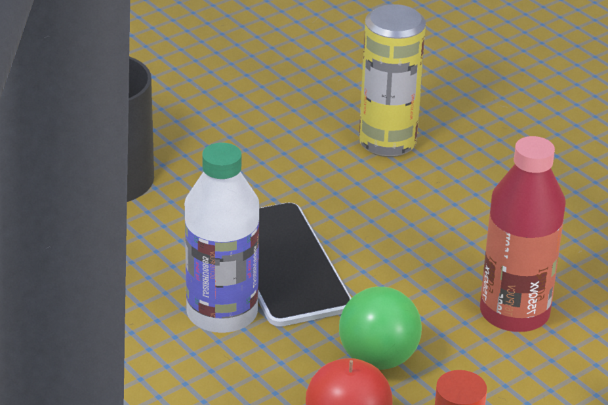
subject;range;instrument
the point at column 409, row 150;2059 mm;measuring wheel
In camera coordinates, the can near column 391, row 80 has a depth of 1991 mm.
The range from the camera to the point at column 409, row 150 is 2059 mm.
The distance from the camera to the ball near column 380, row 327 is 1727 mm.
